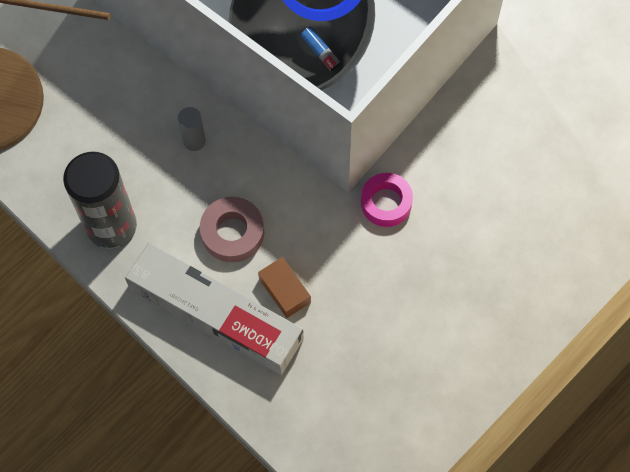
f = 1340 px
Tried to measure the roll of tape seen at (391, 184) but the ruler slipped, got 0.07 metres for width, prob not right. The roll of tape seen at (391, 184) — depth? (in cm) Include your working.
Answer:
True size: about 5.2 cm
Endpoints: (361, 196), (411, 202)
Apparent size = sqrt((411 - 361)^2 + (202 - 196)^2) = 50 px
Depth = focal length * true size / apparent size = 1340 * 5.2 / 50 = 139.4 cm
